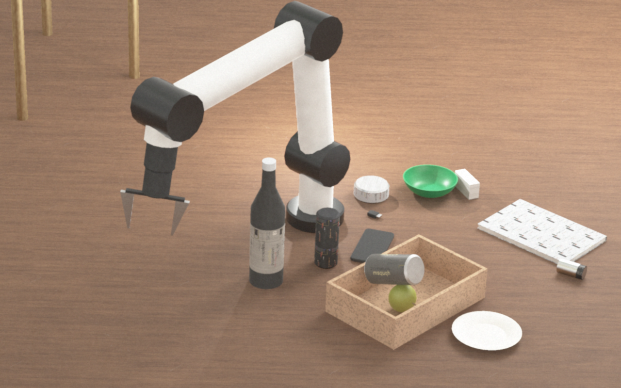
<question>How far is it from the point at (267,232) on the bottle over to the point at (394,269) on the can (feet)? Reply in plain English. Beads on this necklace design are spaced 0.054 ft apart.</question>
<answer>About 0.9 ft, straight-line.</answer>
